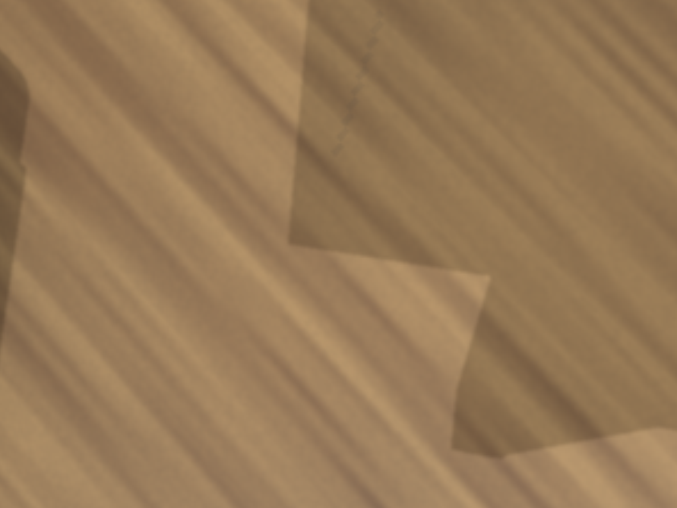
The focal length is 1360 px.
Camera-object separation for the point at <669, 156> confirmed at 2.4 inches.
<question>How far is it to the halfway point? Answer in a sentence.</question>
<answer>It works out to 1.2 inches.</answer>
